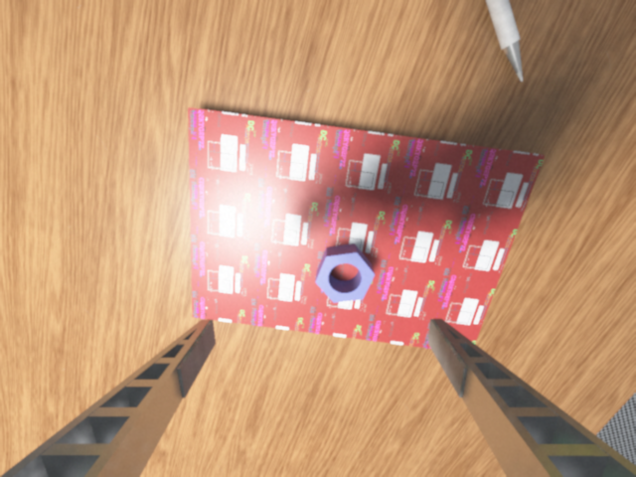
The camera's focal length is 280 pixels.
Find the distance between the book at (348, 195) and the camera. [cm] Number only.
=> 20.9
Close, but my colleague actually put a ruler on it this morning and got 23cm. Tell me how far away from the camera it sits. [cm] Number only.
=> 23
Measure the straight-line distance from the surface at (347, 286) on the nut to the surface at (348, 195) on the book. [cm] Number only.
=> 7.8
